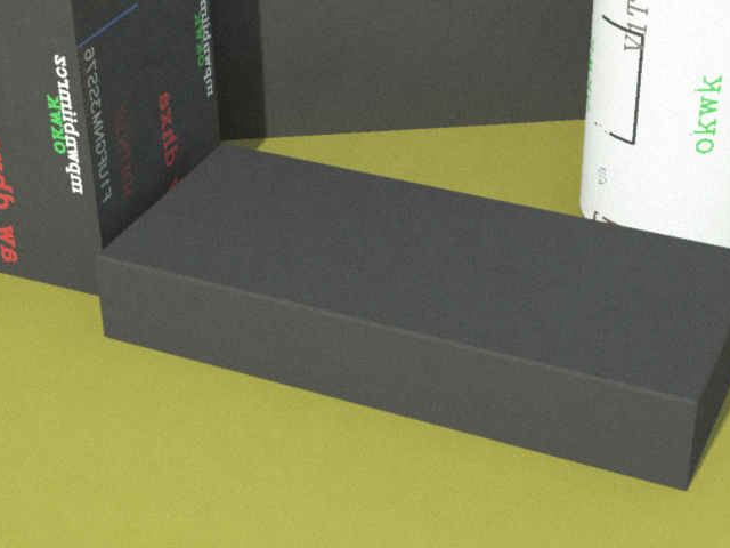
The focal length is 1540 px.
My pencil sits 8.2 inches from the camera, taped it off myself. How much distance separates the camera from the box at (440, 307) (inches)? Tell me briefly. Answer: The depth is 14.2 inches.
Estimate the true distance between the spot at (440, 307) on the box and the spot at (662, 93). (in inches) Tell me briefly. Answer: Around 3.4 inches, point to point.
